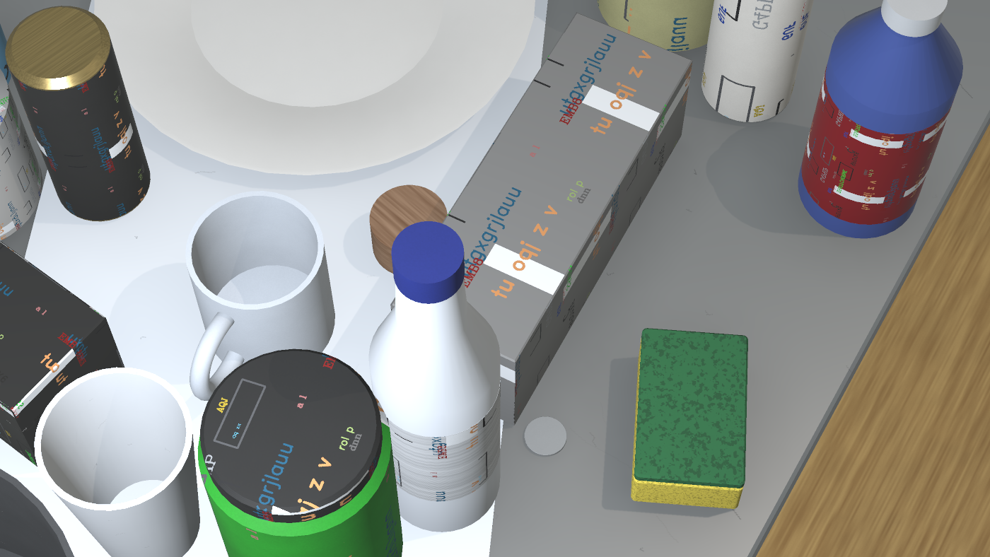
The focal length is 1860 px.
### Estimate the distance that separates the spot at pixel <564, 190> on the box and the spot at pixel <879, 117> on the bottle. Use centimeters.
roughly 16.4 cm

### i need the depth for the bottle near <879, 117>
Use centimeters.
roughly 94.3 cm

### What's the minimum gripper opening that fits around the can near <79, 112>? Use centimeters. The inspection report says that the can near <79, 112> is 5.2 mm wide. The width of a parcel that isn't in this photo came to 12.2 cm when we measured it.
About 5.2 cm, going by the photo. Is 5.2 mm a typo?

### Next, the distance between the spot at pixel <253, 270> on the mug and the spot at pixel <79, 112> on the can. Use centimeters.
roughly 13.5 cm

